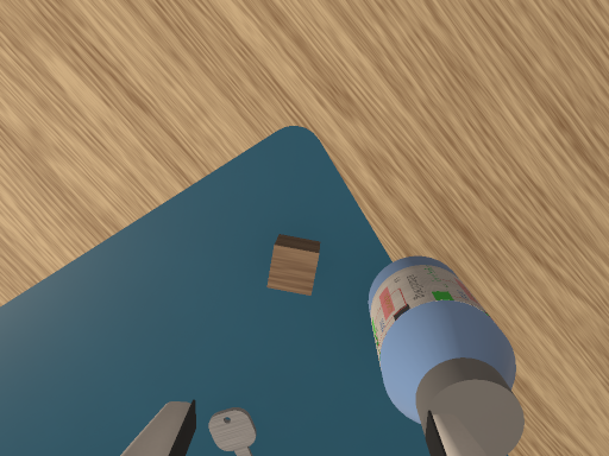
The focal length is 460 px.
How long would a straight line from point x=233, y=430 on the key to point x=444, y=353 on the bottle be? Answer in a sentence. The straight-line distance between point x=233, y=430 on the key and point x=444, y=353 on the bottle is 151 mm.
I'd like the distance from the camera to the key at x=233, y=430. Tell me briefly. The depth at the key at x=233, y=430 is 254 mm.
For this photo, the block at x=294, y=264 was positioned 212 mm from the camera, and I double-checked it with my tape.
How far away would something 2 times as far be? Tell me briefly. That would be 424 mm.
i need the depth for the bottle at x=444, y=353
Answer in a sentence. In camera coordinates, the bottle at x=444, y=353 has a depth of 152 mm.
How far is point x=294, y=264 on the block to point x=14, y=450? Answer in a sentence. Measured in 3D, the distance from point x=294, y=264 on the block to point x=14, y=450 is 208 mm.
